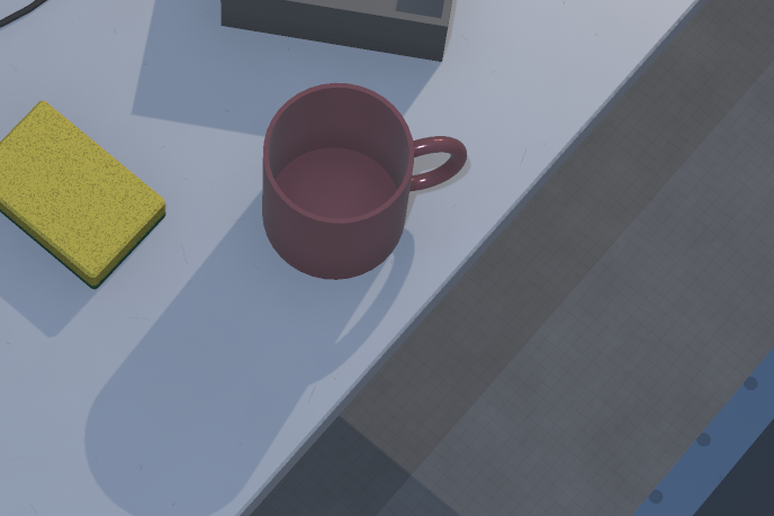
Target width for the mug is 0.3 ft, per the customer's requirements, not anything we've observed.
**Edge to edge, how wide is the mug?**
0.4 ft

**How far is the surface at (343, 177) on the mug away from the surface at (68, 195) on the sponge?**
0.6 ft

